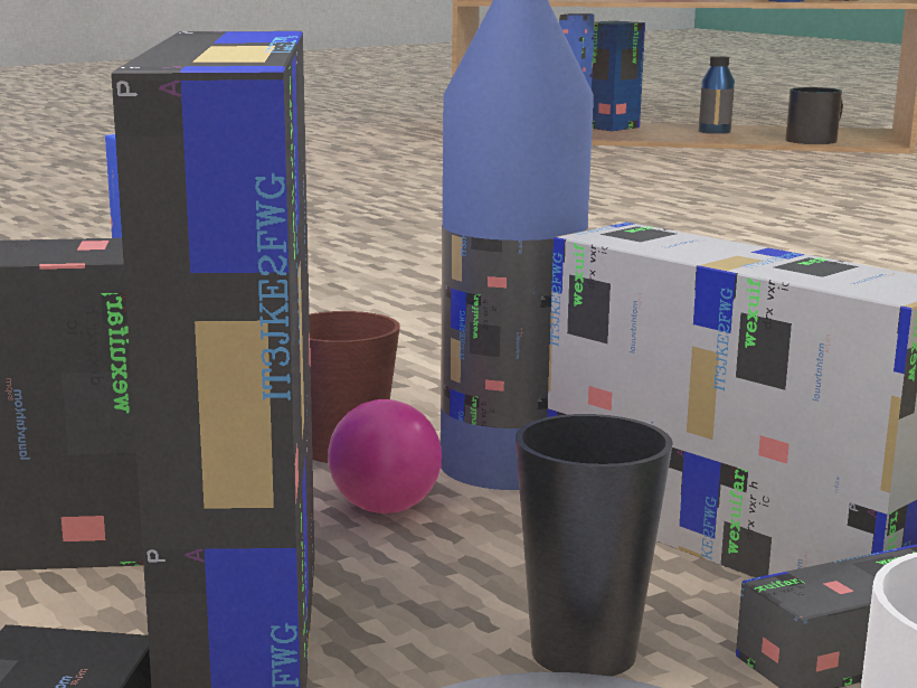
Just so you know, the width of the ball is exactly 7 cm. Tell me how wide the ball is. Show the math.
Actual size = 7.0 cm (from the question)
No estimate is needed, so the answer is 7.0 cm.
